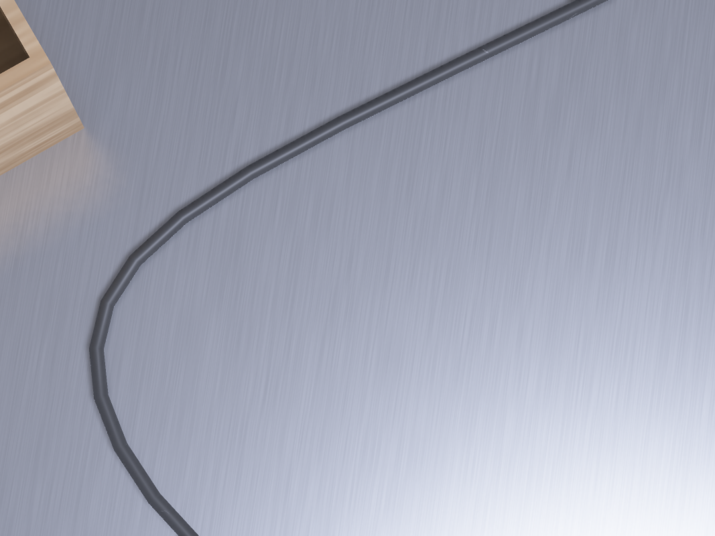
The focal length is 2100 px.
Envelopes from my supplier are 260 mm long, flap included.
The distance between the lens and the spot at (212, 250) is 768 mm.
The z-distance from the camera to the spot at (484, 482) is 753 mm.
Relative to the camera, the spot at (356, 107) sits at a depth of 774 mm.
